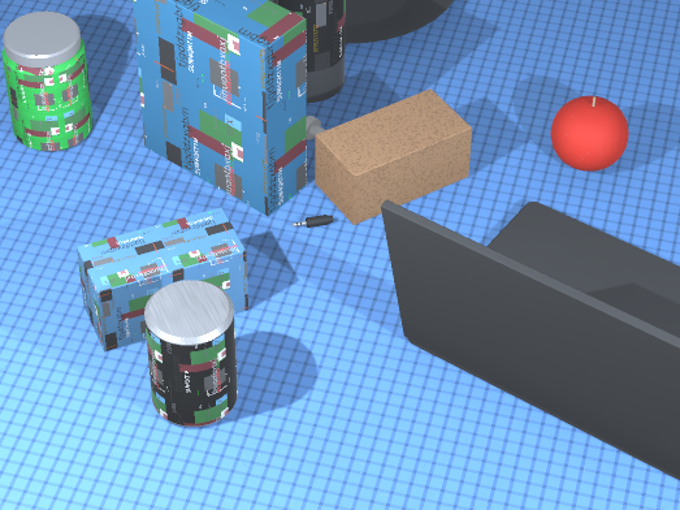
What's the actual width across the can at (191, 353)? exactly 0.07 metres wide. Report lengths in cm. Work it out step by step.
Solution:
True size = 7.0 cm (your figure)
No estimate is needed, so the answer is 7.0 cm.
